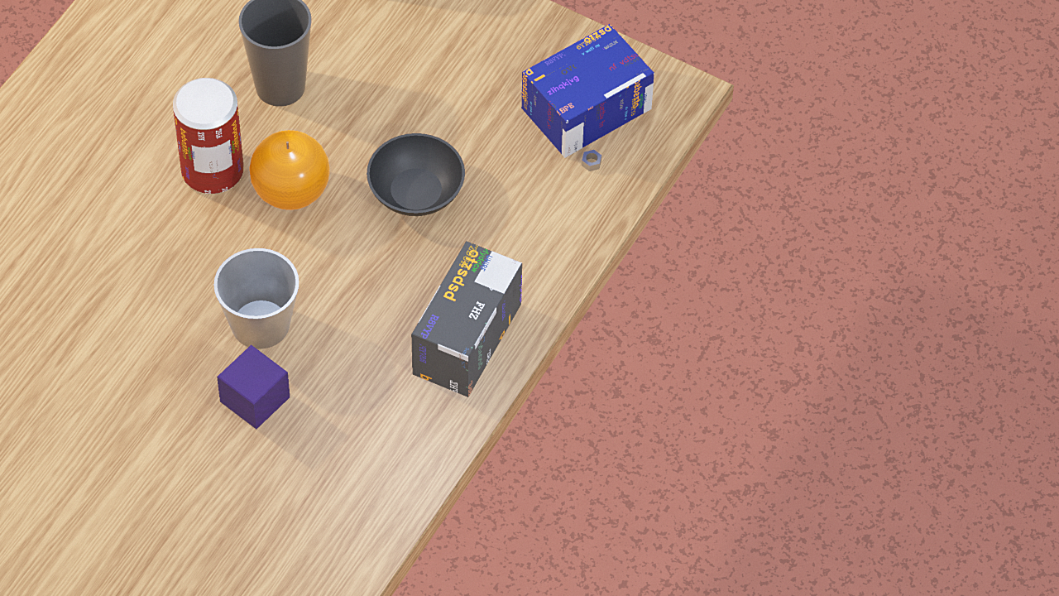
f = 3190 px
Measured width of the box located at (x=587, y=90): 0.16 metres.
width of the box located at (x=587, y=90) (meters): 0.16
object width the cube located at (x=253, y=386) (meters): 0.08
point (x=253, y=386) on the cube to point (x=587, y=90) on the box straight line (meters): 0.6
